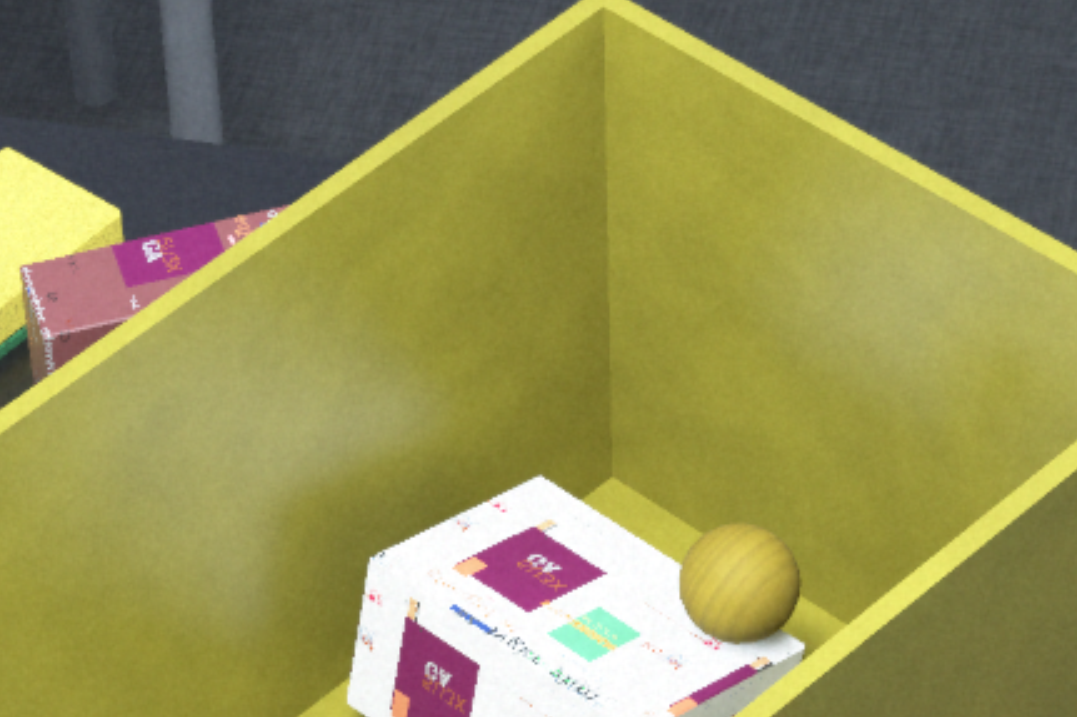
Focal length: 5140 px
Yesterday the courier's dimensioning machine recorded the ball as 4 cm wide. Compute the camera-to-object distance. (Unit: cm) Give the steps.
Actual size = 4.0 cm (given)
Endpoints: (678, 583), (798, 583)
Size in the image = 798 - 678 = 120 px
Depth = focal length * actual size / size in the image = 5140 * 4.0 / 120 = 171.3 cm
